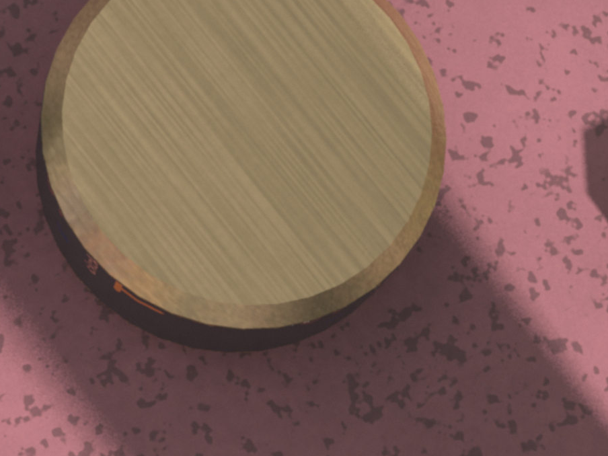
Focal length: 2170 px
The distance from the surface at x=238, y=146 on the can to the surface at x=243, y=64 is 1.8 cm.
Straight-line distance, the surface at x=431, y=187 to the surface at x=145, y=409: 7.8 cm.
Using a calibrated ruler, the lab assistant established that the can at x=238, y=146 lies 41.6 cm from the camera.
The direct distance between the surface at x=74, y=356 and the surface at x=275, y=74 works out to 7 cm.
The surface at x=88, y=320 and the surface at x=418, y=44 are 8.6 cm apart.
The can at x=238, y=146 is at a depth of 41.6 cm.
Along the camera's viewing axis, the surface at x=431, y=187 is 42.2 cm out.
